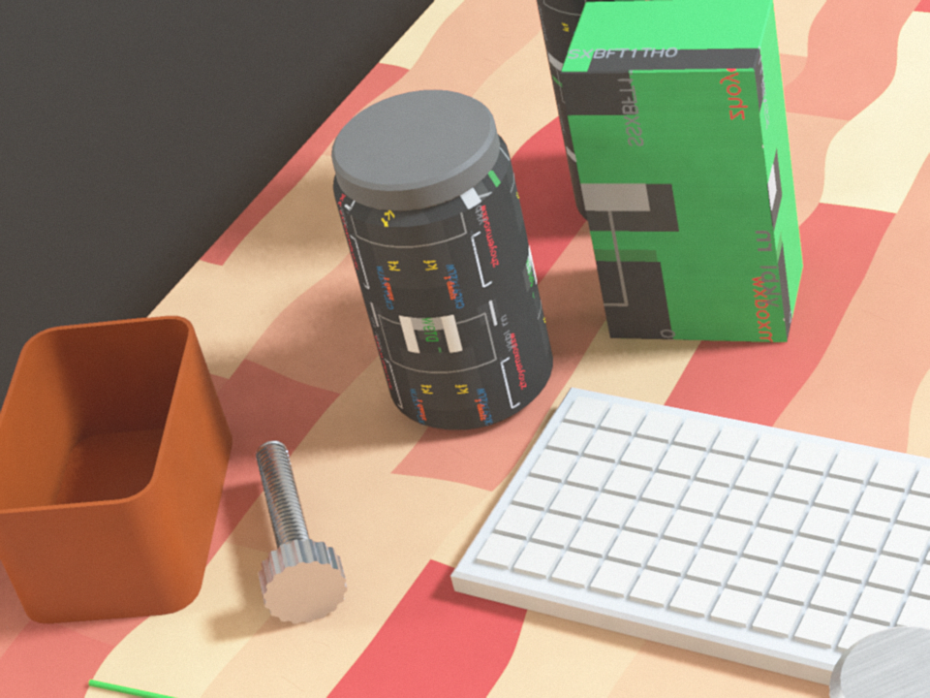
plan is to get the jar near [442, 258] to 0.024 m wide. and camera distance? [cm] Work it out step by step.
Actual span ≈ 8.2 cm
Endpoints: (358, 281), (527, 238)
Span in the image = √((527 − 358)² + (281 − 238)²) = 174 px
Focal length ≈ 2180 px
Depth = focal length × actual span / span in the image = 2180 × 8.2 / 174 = 102.7 cm
